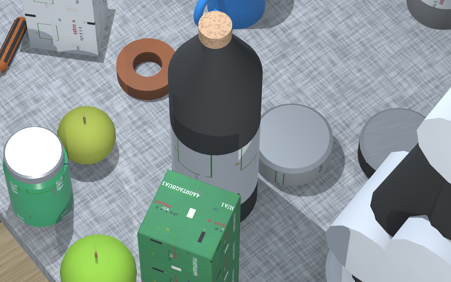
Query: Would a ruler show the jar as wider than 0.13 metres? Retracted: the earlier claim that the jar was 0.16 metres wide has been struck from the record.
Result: No.
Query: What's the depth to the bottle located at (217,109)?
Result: 1.52 metres.
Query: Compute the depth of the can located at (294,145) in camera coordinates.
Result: 1.73 metres.
